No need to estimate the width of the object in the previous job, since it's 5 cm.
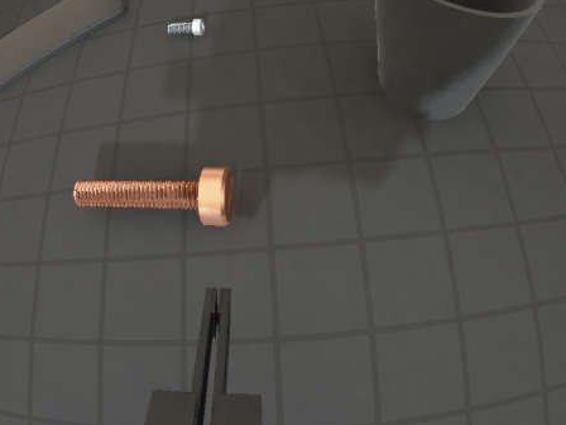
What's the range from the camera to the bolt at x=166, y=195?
Approximately 20.3 cm.
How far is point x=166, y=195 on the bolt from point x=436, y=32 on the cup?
Straight line: 15.4 cm.
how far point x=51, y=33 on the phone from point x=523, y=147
The distance is about 37.1 cm.
